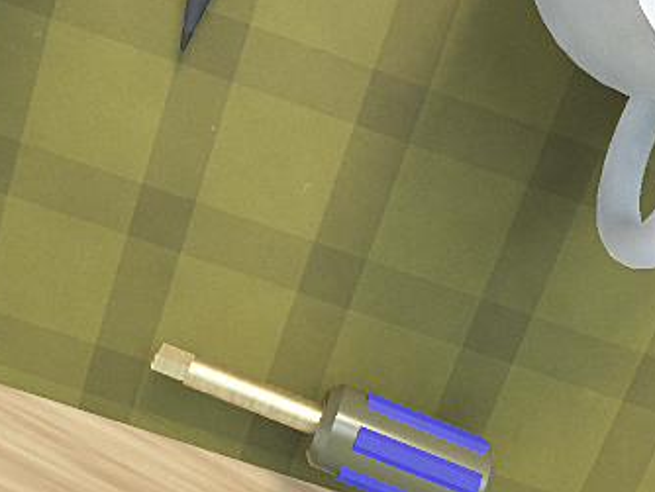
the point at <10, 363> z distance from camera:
247 mm.
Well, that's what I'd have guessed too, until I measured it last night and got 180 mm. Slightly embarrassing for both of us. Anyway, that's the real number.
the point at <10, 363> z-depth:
180 mm.
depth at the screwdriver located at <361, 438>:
160 mm.
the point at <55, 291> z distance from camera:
176 mm.
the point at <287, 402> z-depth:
166 mm.
